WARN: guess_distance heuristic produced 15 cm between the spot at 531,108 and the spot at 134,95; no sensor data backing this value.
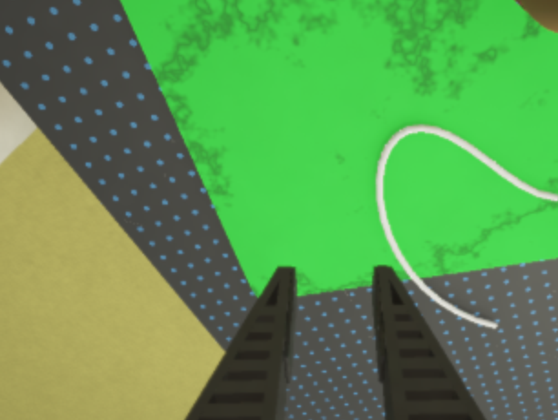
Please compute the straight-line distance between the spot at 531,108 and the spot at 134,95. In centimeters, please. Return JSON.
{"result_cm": 22.8}
